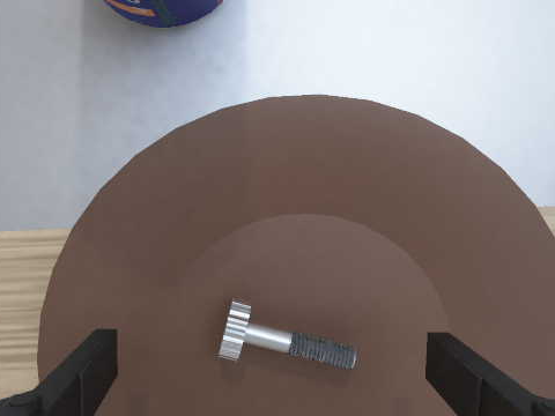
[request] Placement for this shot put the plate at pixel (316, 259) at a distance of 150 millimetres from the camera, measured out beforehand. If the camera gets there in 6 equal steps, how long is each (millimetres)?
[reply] 25
